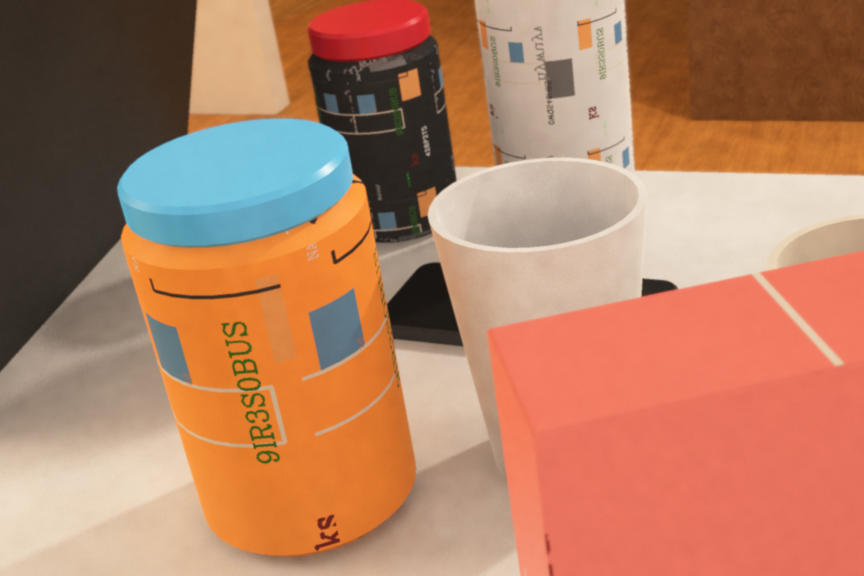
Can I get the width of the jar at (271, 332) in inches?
3 inches
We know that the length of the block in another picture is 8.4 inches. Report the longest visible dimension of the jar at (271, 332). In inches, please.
6 inches
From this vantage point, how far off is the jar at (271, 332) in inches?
15 inches
